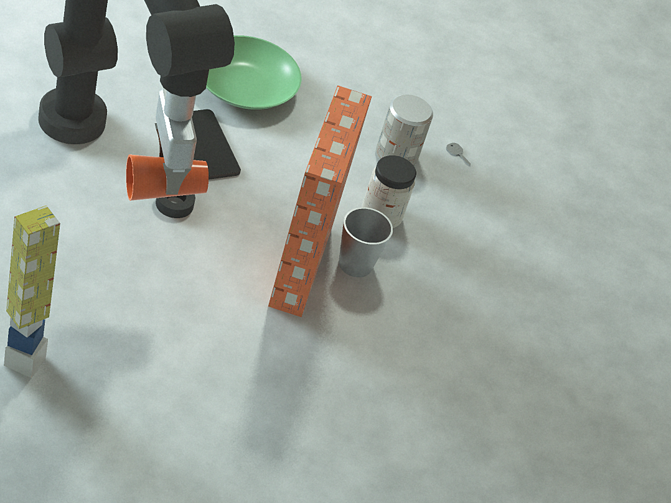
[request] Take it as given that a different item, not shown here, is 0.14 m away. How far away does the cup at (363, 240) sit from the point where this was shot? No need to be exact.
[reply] around 2.5 m
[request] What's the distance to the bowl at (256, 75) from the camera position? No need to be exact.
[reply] around 2.7 m
